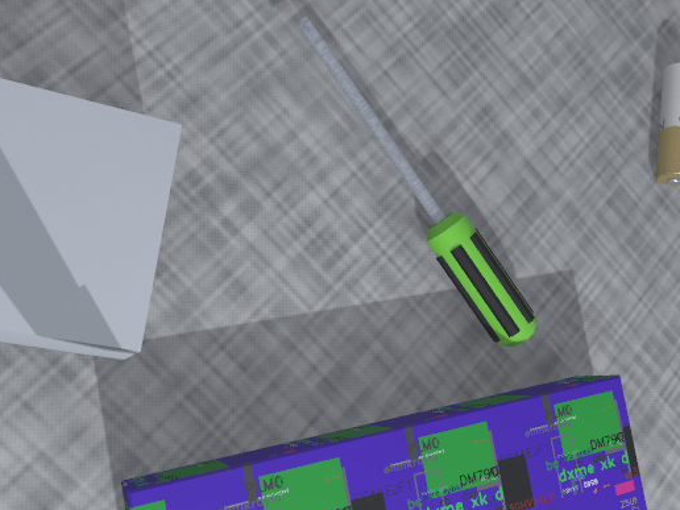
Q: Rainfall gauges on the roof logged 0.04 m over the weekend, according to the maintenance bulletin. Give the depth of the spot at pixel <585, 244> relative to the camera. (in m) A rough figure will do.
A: 0.3 m
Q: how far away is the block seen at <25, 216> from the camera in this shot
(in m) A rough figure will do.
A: 0.18 m
